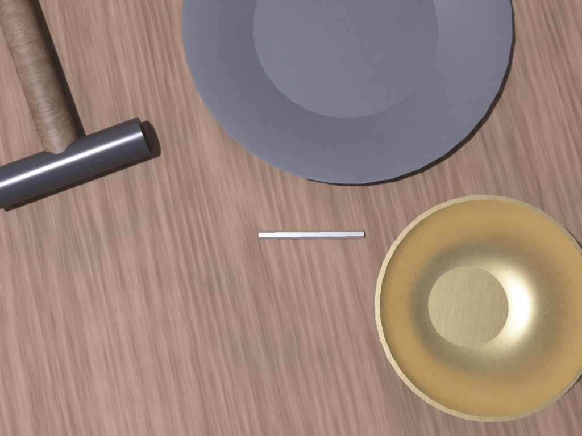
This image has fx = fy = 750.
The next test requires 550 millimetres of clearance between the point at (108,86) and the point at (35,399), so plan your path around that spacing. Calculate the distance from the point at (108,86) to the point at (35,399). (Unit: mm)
219
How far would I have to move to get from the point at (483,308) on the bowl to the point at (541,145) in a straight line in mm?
122
